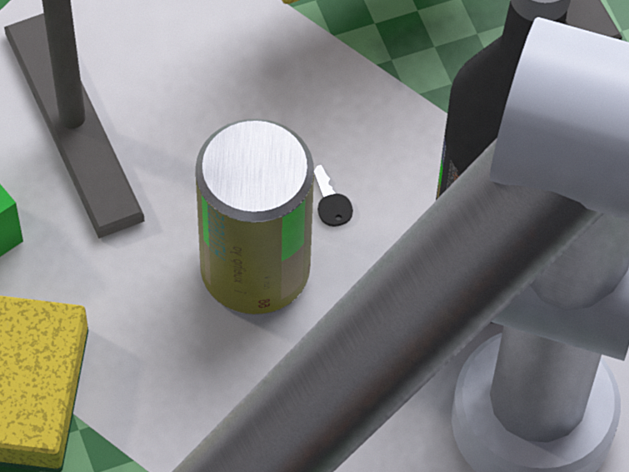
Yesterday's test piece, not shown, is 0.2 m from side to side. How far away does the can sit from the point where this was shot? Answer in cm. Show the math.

True size: about 6.4 cm
Opposite edges: (197, 216), (312, 216)
Apparent size = 312 - 197 = 115 px
Focal length: about 2340 px
Distance from the camera = focal length * true size / apparent size = 2340 * 6.4 / 115 = 130.2 cm
